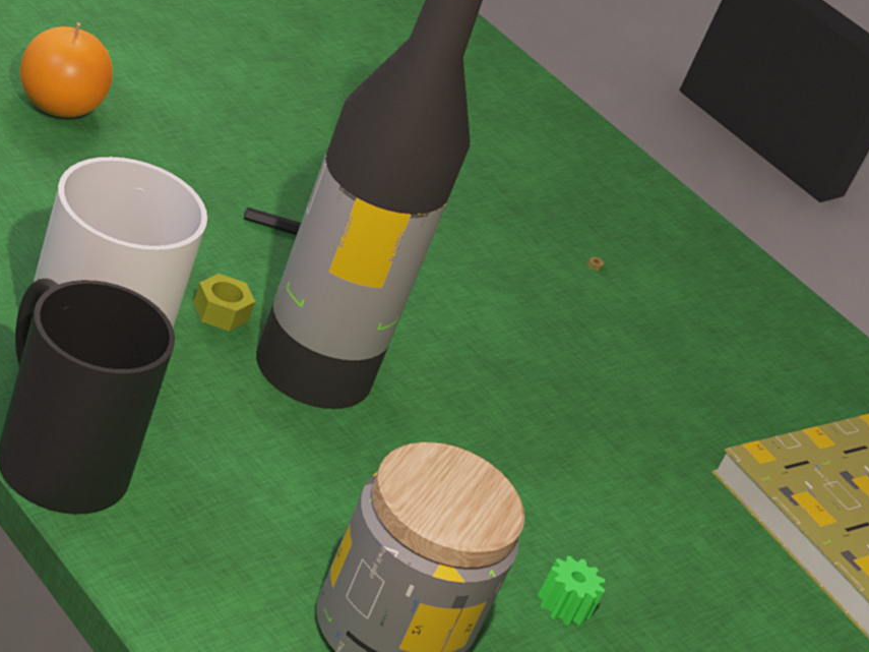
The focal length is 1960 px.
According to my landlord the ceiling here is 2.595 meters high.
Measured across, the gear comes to 0.03 meters.
